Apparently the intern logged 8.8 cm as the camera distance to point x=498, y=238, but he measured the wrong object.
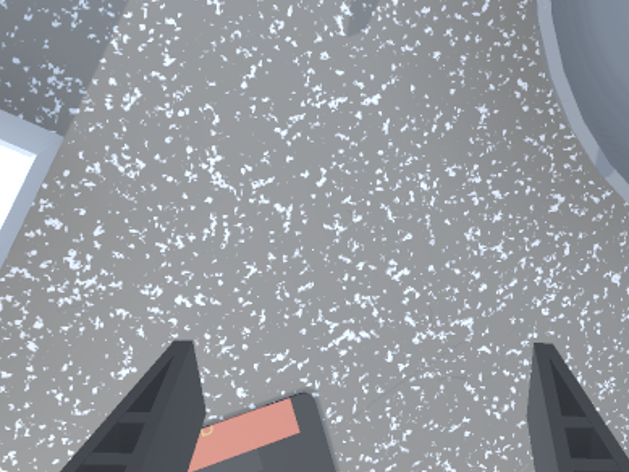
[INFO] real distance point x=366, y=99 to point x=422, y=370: 7.2 cm
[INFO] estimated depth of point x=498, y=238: 19.4 cm
